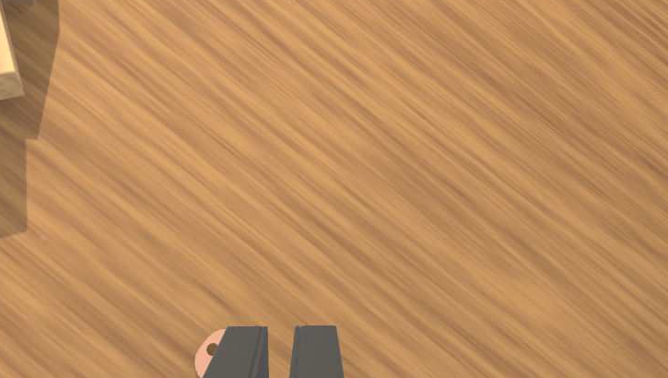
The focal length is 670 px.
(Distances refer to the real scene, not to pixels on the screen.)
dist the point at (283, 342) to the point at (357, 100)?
A straight line from the point at (283, 342) to the point at (357, 100) would be 9.5 centimetres long.
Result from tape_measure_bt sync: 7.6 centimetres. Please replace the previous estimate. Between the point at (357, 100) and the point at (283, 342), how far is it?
The direct distance between the point at (283, 342) and the point at (357, 100) works out to 7.6 centimetres.
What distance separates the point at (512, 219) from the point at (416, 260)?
The Euclidean distance from the point at (512, 219) to the point at (416, 260) measures 3.5 centimetres.
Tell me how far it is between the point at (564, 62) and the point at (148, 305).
The point at (564, 62) and the point at (148, 305) are 15.7 centimetres apart.
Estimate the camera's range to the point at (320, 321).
The depth of the point at (320, 321) is 18.2 centimetres.
